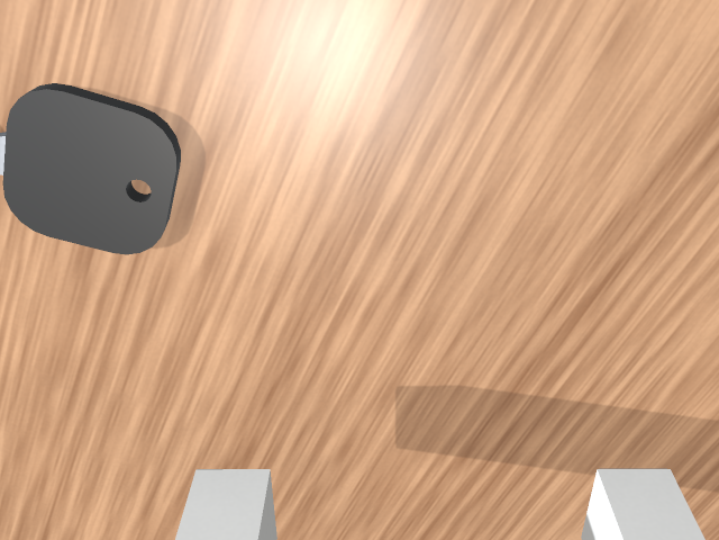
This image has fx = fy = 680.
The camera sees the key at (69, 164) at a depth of 109 mm.
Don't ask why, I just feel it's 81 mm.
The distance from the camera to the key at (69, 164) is 109 mm.
